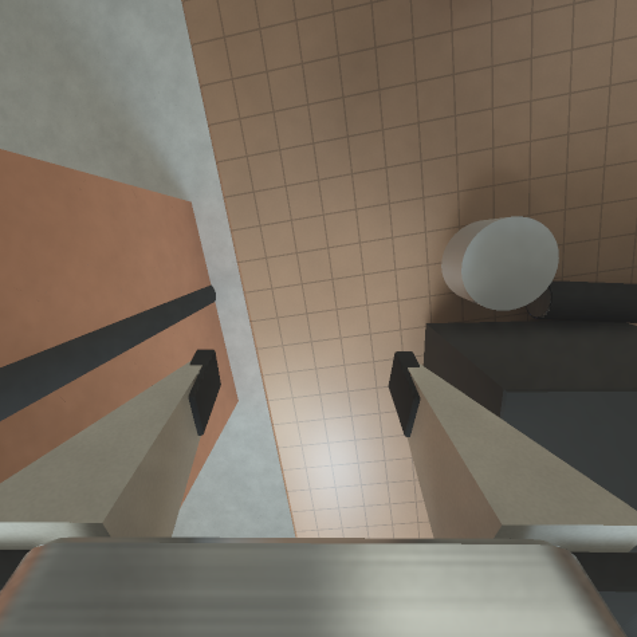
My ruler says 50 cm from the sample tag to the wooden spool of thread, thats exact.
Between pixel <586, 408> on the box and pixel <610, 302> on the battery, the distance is 8.9 cm.
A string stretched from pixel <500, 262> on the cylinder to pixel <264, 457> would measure 109.5 cm.
